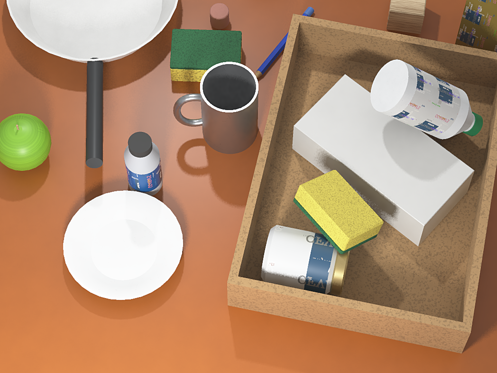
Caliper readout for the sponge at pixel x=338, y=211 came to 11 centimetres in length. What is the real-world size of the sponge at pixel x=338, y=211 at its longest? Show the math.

Physical span = 11.0 cm (given)
There's nothing to calculate: the length is 11.0 cm.
